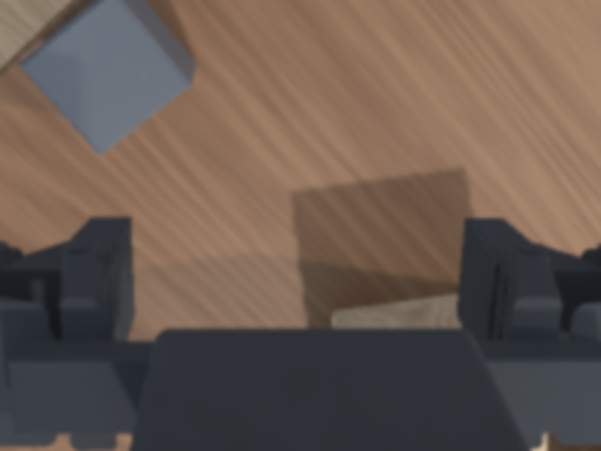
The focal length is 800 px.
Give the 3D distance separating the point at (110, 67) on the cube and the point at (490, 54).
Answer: Around 0.121 m, point to point.
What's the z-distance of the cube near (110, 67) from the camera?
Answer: Close to 0.214 m.
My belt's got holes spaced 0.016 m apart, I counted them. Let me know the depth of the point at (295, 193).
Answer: 0.269 m or so.
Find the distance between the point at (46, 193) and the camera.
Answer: Around 0.262 m.
